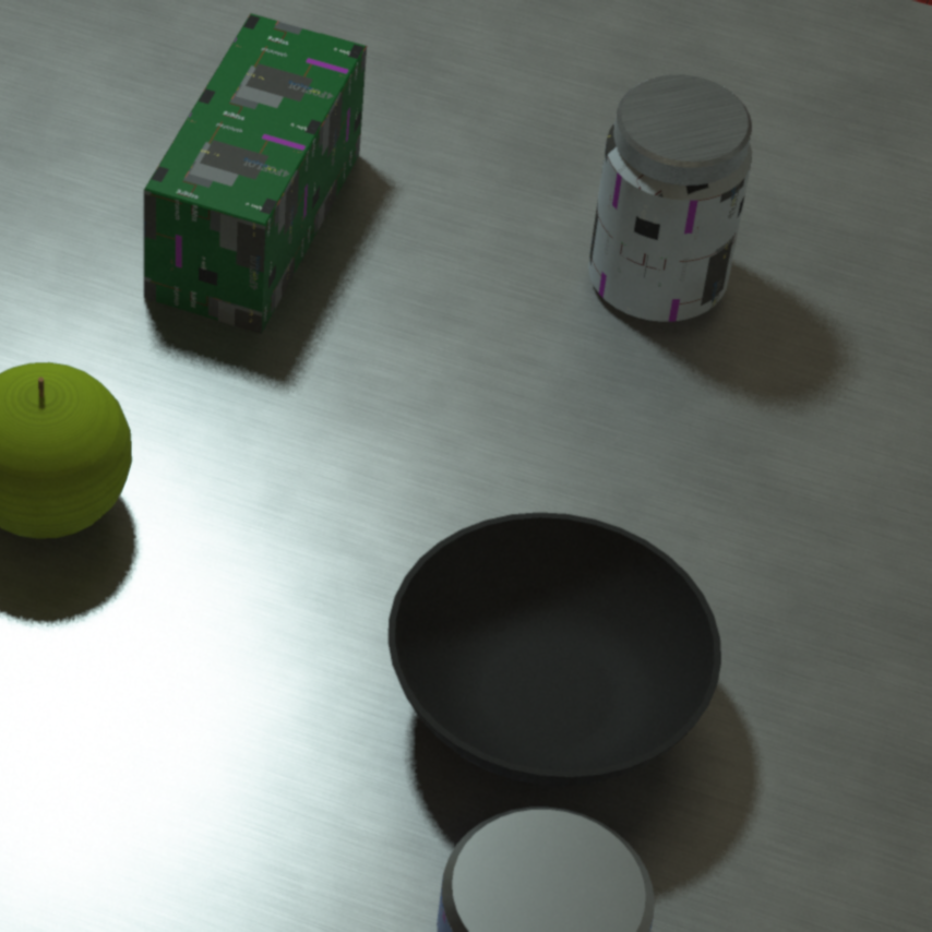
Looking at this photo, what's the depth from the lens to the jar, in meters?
1.46 meters
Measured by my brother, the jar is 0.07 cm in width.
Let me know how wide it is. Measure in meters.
That 0.07 cm doesn't fit this picture. I'd estimate 0.07 meters.
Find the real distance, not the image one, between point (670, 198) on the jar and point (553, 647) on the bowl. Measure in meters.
0.22 meters
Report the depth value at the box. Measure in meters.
1.48 meters
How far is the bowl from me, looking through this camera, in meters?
1.39 meters
